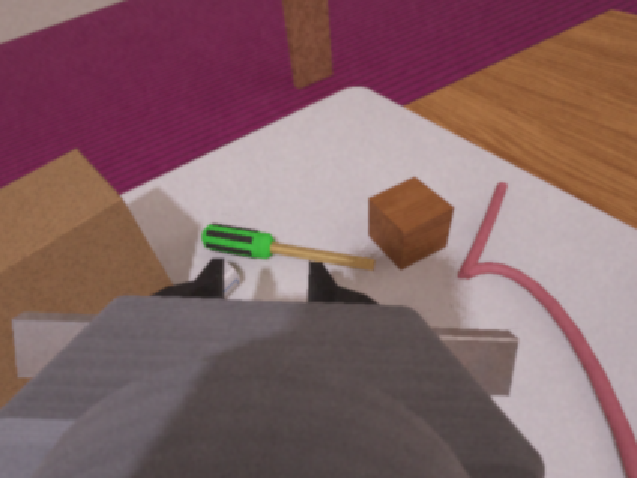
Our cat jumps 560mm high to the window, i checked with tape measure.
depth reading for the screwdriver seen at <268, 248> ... 233mm
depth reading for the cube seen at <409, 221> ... 212mm
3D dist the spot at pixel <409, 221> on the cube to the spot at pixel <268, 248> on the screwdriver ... 78mm
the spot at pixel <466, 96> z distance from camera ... 338mm
